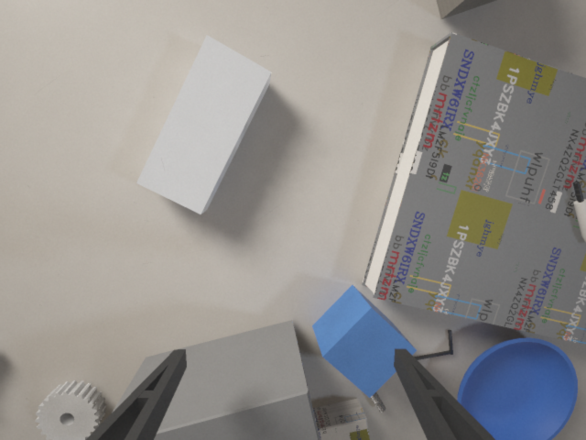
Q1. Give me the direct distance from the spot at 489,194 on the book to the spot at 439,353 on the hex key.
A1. around 0.126 metres

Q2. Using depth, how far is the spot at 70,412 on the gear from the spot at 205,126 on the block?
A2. around 0.21 metres

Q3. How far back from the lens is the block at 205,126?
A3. around 0.198 metres

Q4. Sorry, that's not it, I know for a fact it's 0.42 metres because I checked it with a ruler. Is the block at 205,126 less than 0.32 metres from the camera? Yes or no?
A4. no

